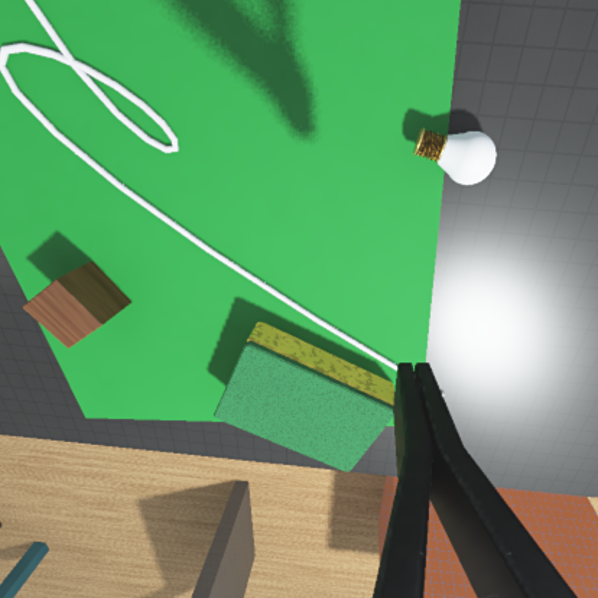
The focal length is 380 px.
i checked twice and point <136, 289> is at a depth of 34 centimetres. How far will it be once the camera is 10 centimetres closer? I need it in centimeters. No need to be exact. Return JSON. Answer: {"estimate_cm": 24}
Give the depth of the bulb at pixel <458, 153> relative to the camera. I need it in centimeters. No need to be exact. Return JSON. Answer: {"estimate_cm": 23}
